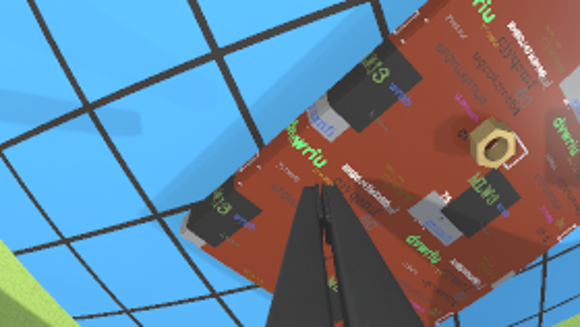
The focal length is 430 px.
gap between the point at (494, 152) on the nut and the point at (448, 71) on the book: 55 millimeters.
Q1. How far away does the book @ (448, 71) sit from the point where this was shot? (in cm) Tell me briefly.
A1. The depth is 19.2 centimeters.

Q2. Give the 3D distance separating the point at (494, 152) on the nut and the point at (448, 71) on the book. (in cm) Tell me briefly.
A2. That's given as 5.5 centimeters.

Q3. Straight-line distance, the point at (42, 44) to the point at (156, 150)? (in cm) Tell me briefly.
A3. I get 8.5 centimeters.

